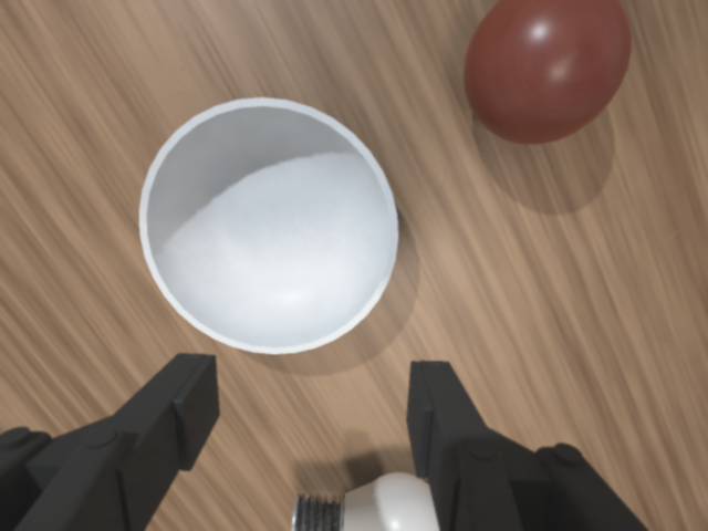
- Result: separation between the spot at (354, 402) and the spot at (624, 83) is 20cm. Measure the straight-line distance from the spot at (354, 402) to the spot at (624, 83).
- 20cm.
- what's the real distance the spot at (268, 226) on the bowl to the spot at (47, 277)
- 11.7cm.
